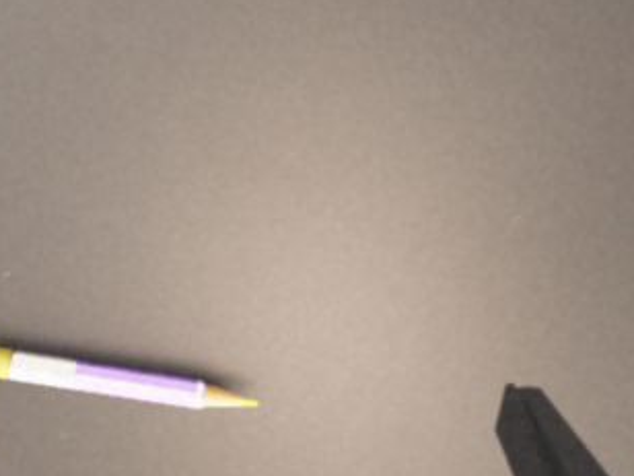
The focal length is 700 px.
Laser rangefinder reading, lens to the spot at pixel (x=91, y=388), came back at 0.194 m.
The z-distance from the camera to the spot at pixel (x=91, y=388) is 0.194 m.
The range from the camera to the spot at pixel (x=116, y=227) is 0.174 m.
